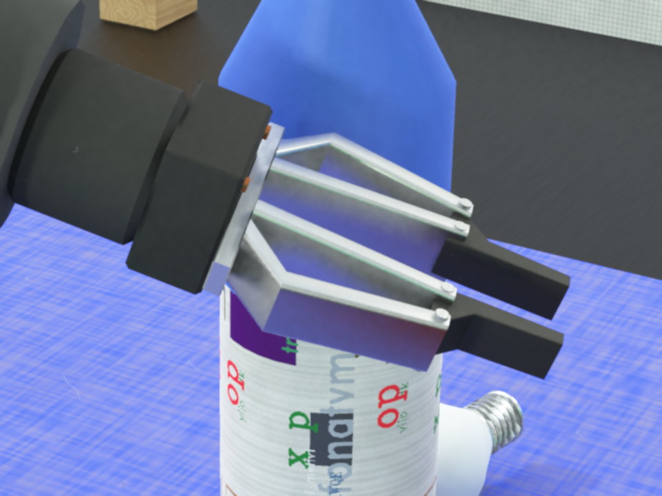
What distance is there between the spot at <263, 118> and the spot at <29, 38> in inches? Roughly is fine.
3 inches
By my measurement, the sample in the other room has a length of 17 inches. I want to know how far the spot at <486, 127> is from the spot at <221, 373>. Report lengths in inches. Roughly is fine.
93 inches
